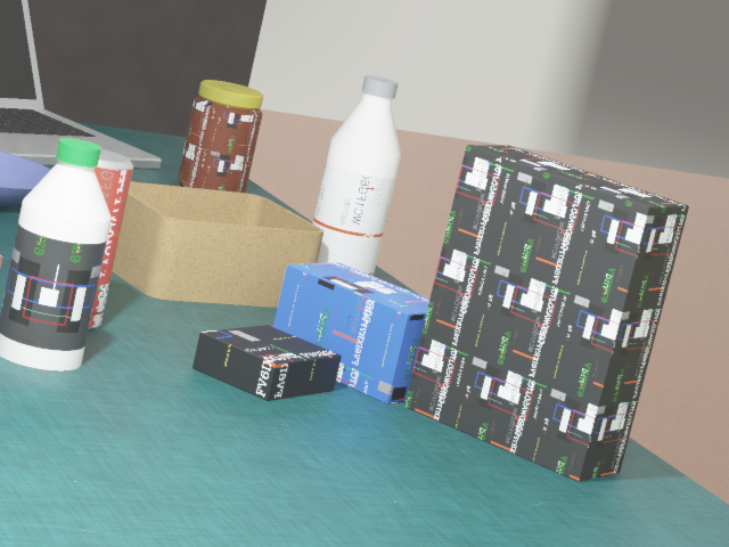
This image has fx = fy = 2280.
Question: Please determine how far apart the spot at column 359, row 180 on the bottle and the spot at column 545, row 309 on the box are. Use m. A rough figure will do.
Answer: The distance from the spot at column 359, row 180 on the bottle to the spot at column 545, row 309 on the box is 0.4 metres.

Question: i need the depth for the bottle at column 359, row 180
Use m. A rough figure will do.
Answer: The bottle at column 359, row 180 is at a depth of 2 metres.

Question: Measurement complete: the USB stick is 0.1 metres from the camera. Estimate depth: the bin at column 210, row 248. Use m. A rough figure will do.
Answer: Seen from the camera, the bin at column 210, row 248 lies at a depth of 1.9 metres.

